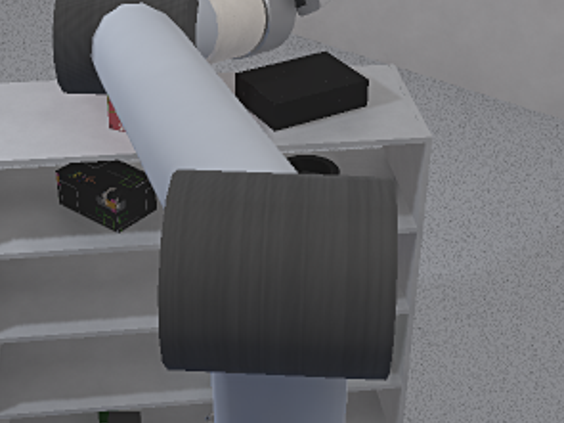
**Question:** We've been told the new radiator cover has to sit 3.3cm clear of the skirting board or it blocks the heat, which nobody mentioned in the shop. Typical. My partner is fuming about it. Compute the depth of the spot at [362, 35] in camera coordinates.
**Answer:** It's about 352.4cm away.

